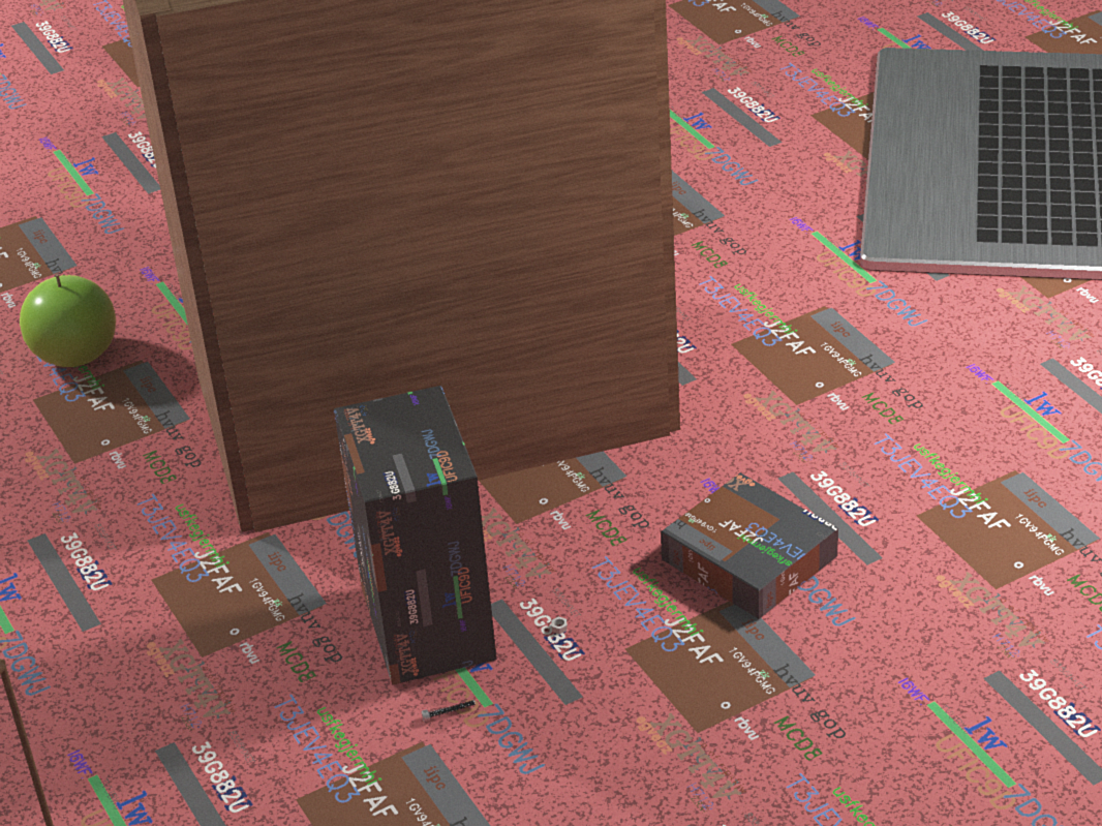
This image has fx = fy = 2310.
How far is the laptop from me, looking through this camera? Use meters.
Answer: 1.88 meters
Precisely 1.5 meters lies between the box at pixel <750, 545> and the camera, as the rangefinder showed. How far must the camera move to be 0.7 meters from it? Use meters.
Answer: 0.8 meters
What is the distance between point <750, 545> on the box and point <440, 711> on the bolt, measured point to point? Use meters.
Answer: 0.23 meters
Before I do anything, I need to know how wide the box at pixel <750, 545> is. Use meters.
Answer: 0.09 meters
